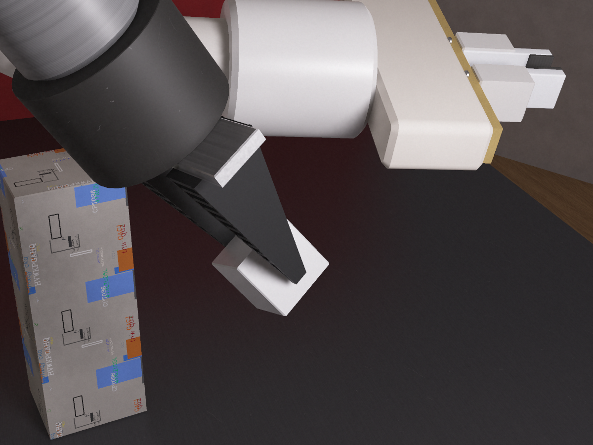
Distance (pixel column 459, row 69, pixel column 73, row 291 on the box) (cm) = 30.5
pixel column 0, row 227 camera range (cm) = 97
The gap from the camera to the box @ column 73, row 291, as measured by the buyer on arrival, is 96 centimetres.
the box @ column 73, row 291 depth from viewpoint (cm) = 96
